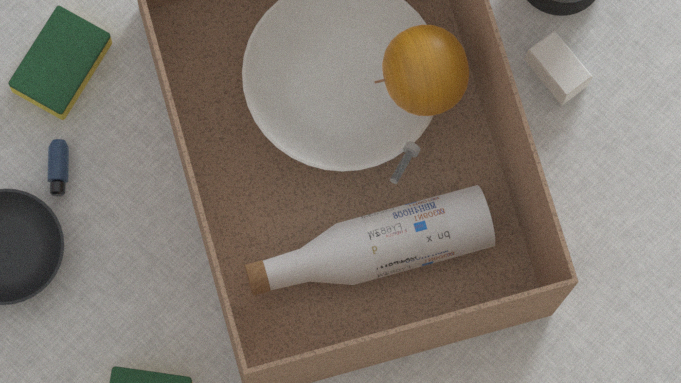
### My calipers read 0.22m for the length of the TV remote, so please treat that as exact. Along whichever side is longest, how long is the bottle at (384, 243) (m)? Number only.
0.23

